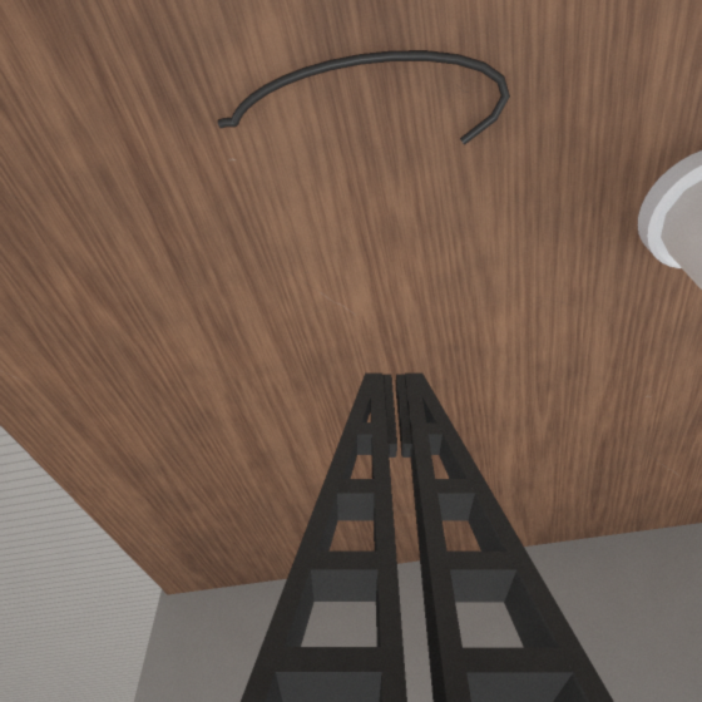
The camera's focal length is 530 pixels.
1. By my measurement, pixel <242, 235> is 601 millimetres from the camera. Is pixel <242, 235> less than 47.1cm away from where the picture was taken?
No.
